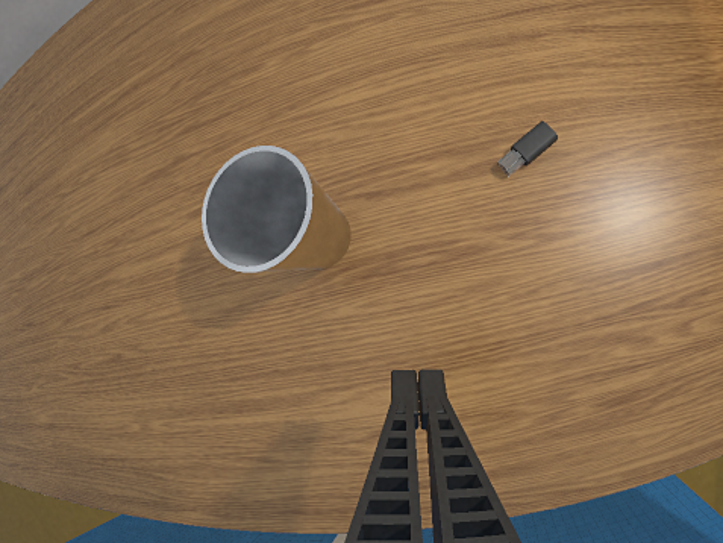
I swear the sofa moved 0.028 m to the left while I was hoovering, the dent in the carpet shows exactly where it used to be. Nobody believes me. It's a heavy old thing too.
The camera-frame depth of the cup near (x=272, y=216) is 0.265 m.
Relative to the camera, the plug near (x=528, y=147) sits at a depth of 0.244 m.
